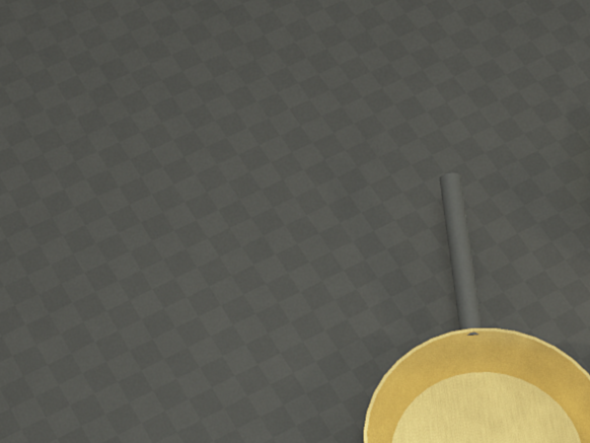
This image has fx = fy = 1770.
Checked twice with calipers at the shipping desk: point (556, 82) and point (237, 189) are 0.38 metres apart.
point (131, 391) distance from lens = 1.76 metres
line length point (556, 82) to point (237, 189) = 0.38 metres
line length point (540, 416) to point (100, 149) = 0.56 metres
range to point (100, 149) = 1.92 metres
